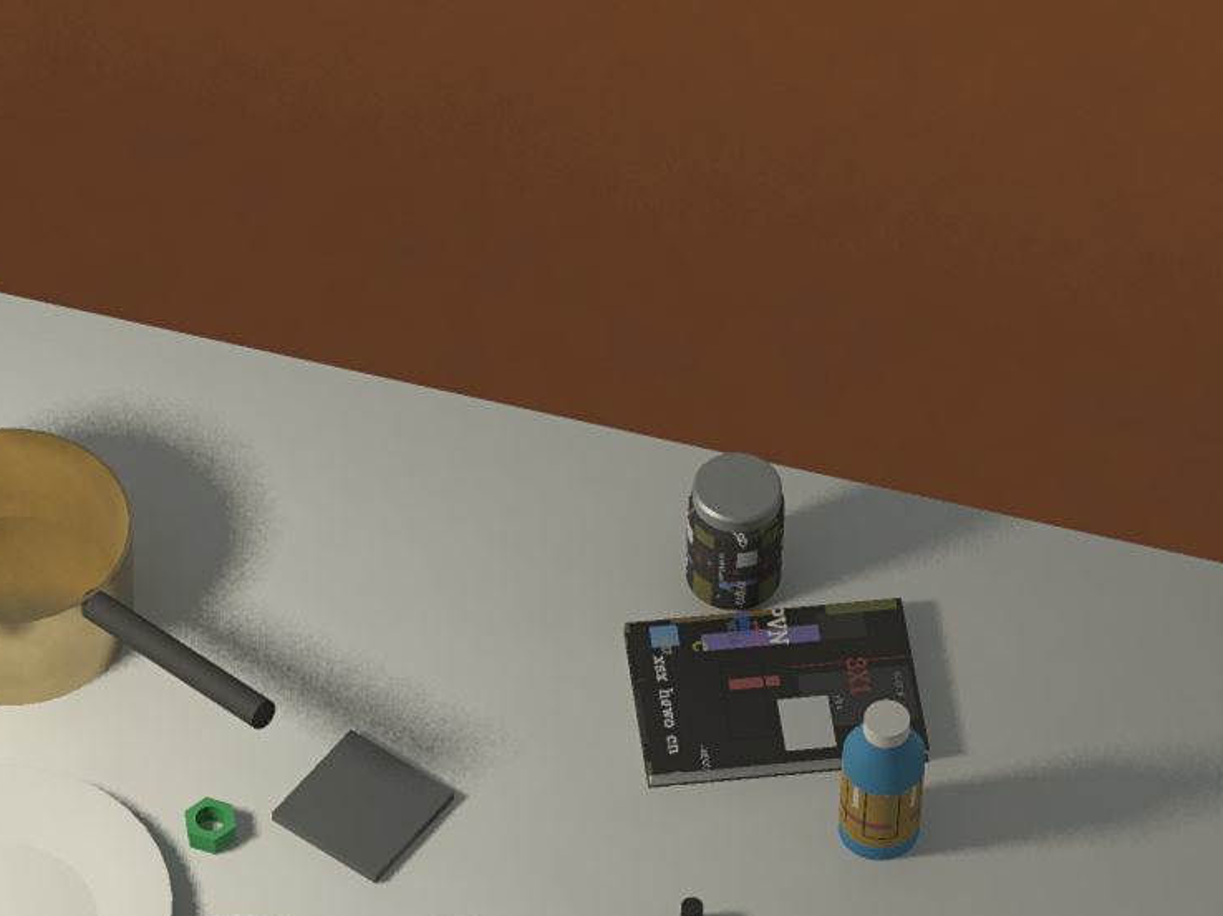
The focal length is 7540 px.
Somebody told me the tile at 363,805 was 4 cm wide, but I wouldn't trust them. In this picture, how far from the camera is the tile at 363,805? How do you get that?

Actual size ≈ 8.9 cm
Edges: (310, 773), (417, 839)
Apparent size = √((417 − 310)² + (839 − 773)²) = 126 px
Depth = focal length × actual size ÷ apparent size = 7540 × 8.9 ÷ 126 = 532.6 cm
